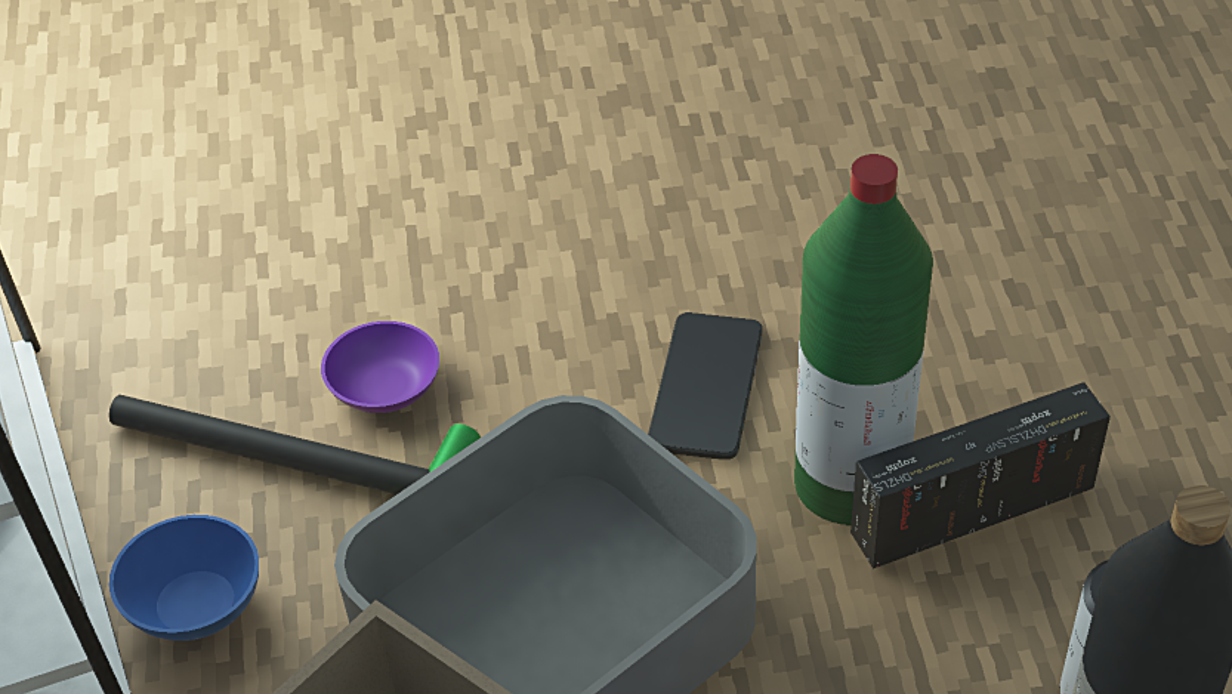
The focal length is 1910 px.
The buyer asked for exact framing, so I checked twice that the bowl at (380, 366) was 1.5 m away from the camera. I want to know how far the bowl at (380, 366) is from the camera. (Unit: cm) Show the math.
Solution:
Distance = 150.0 cm, as given
Answer: 150.0 cm
